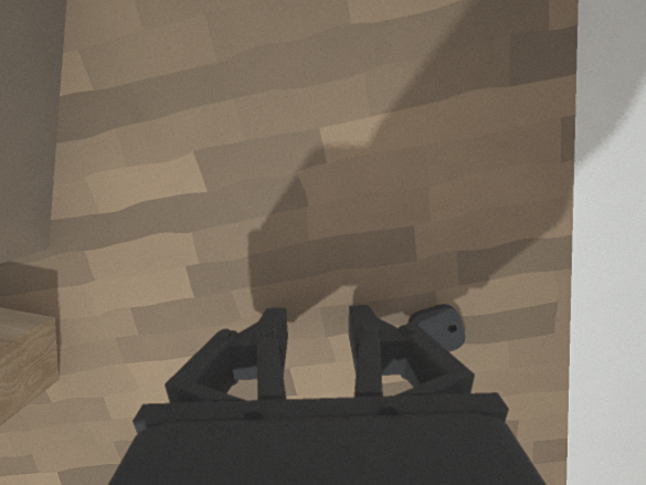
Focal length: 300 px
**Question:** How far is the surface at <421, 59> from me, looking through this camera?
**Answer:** roughly 4.2in

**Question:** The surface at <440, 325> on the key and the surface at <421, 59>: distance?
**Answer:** roughly 4.1in

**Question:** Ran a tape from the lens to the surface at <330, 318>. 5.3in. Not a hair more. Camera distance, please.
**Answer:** 5.3in

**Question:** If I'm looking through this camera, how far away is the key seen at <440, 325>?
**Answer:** roughly 5.1in

